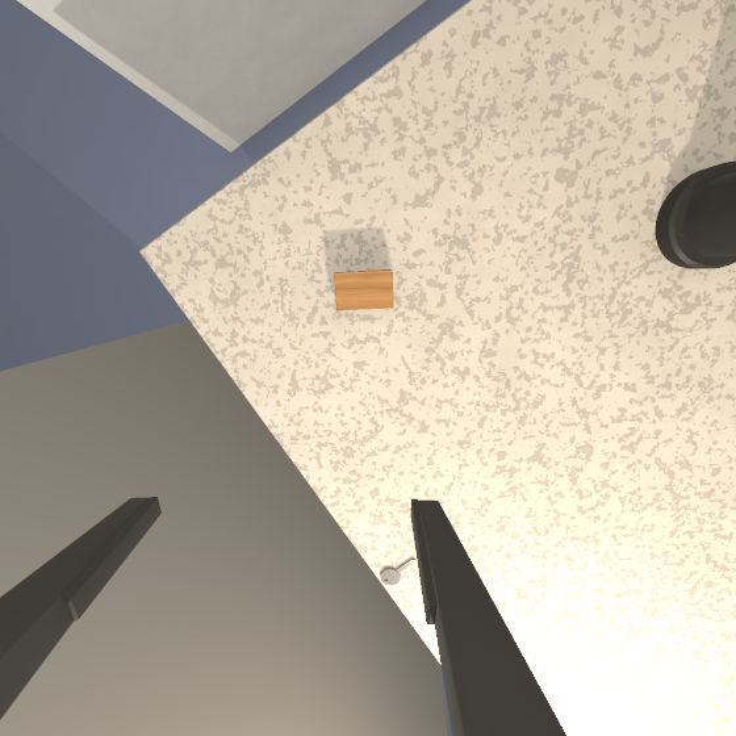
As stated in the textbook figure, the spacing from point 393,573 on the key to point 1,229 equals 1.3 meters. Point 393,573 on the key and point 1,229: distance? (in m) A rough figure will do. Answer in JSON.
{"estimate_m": 1.3}

